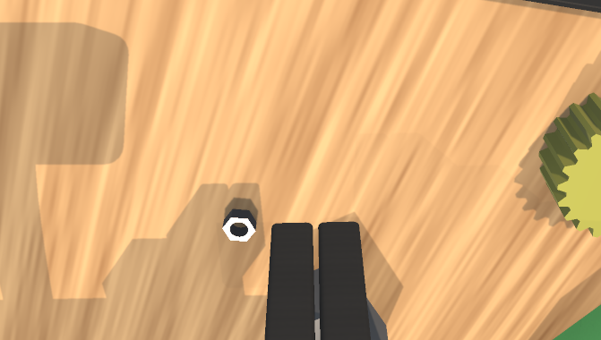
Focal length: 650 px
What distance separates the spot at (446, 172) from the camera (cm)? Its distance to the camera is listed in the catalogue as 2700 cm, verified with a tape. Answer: Roughly 20.9 cm. The 2700 cm figure must have the wrong number or unit.
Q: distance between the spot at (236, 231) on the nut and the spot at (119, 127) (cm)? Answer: 5.2 cm
